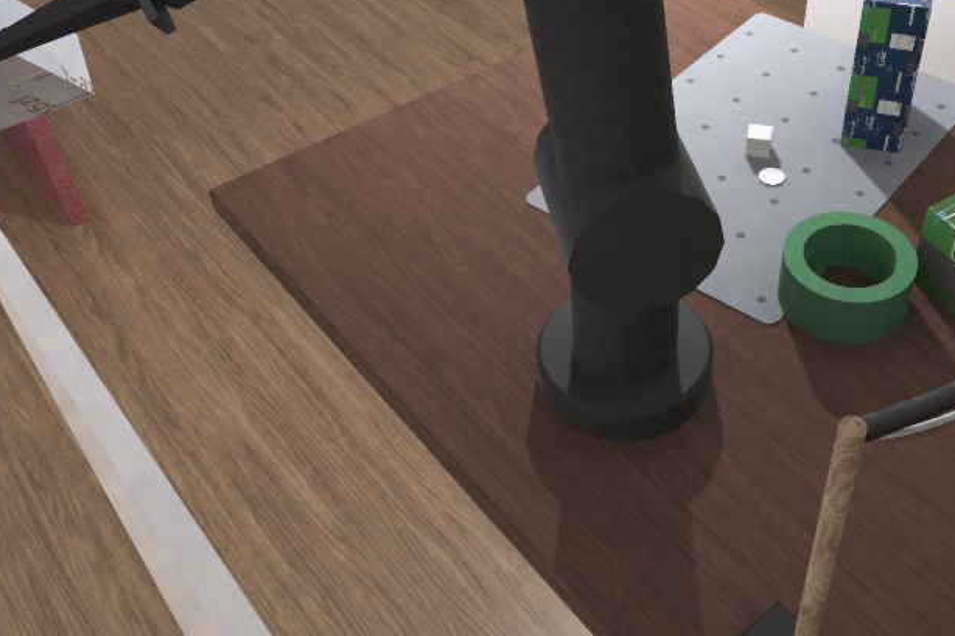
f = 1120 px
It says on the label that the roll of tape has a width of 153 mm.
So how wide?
153 mm
